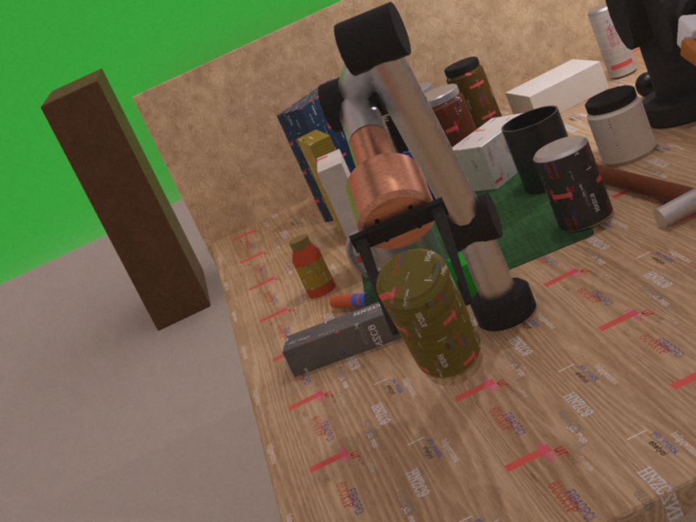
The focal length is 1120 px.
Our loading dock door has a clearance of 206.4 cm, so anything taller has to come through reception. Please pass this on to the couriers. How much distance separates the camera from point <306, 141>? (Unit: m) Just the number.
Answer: 1.817
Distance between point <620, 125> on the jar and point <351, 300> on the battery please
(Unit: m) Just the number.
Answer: 0.463
